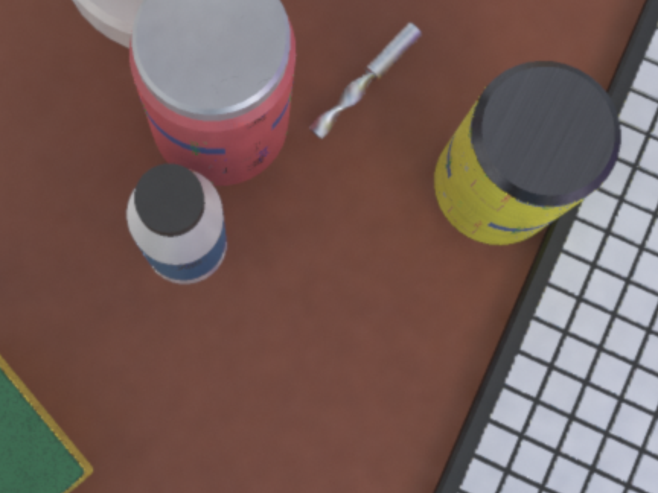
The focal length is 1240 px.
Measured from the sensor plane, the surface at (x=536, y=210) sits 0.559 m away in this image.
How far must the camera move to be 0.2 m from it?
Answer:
0.359 m
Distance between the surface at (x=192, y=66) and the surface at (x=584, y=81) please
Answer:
~0.173 m
